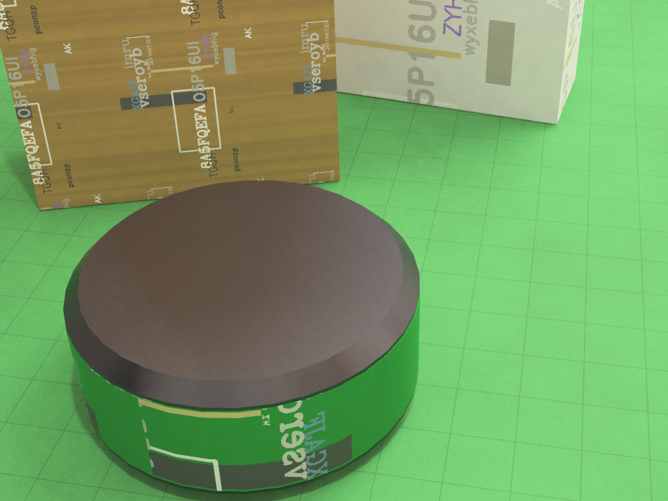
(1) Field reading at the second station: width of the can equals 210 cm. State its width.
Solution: It looks closer to 8.1 cm, so I'd double-check that 210 cm.
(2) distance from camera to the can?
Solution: 23 cm.
